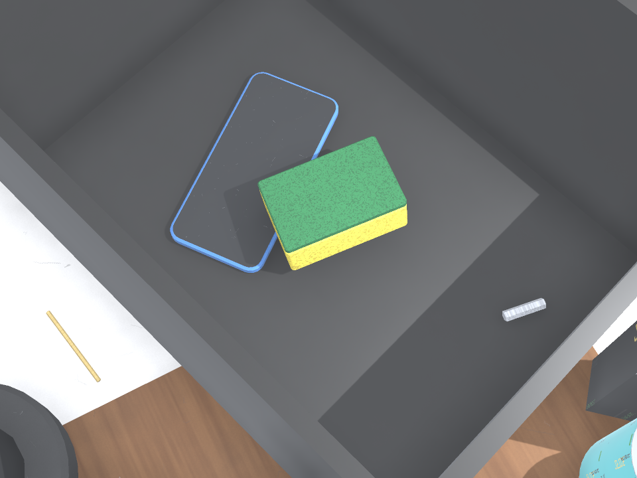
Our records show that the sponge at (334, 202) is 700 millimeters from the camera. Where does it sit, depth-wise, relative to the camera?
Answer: 700 millimeters
